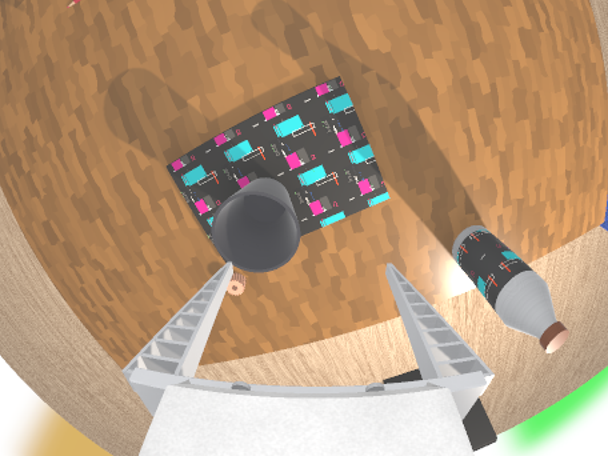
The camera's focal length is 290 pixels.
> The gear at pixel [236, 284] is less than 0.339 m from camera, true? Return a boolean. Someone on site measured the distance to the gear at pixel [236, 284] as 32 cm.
True
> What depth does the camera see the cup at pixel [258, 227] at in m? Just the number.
0.282
